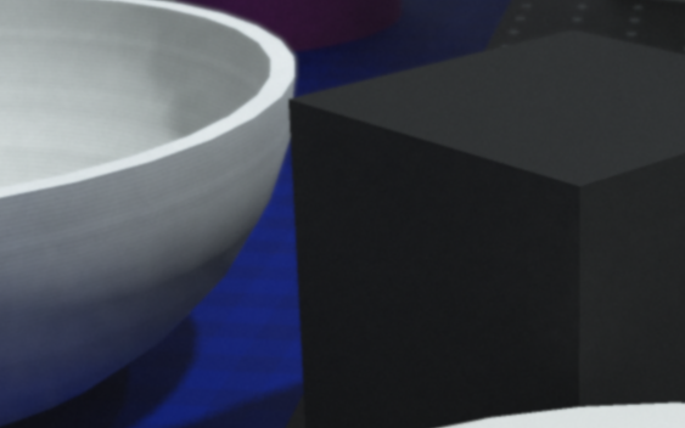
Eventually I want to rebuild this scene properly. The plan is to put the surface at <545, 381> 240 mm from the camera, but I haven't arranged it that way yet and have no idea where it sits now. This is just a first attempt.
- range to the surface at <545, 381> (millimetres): 191
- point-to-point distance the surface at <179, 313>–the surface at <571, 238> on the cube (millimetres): 65
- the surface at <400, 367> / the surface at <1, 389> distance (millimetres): 45
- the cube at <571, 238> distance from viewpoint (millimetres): 183
